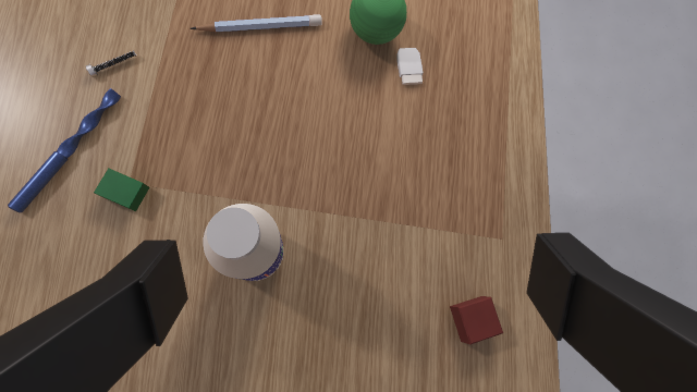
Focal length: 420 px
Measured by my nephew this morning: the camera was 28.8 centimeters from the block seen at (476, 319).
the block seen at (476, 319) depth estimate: 28.8 centimeters
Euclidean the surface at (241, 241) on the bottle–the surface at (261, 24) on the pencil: 20.7 centimeters
